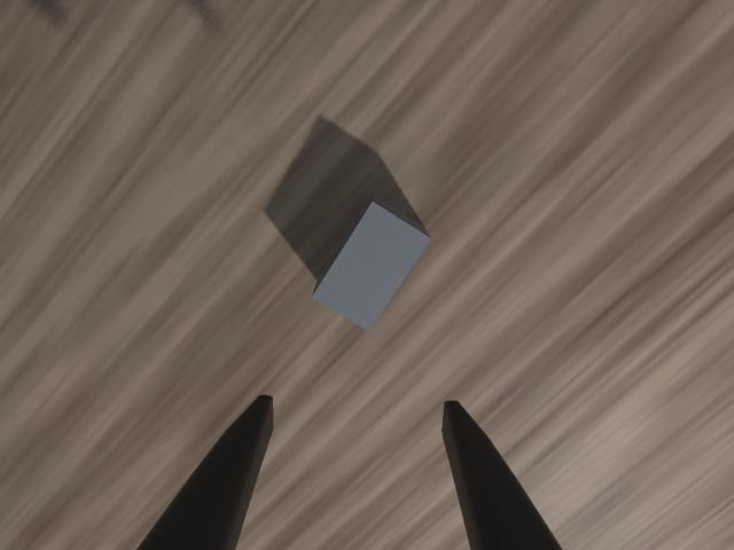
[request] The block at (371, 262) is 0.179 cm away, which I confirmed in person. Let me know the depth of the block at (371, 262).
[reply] 0.179 cm can't be right. It looks like about 0.179 m.
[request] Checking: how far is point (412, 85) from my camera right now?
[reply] approximately 0.184 m
